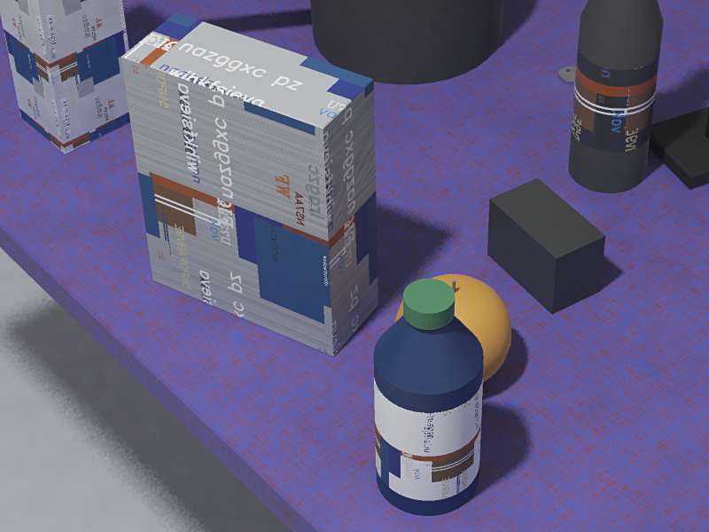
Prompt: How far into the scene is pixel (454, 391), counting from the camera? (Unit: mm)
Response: 957 millimeters

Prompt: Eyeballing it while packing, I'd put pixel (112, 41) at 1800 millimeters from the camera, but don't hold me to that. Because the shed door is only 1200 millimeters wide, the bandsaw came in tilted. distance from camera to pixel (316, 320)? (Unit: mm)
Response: 1120 millimeters

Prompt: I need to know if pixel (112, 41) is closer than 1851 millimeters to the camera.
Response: Yes

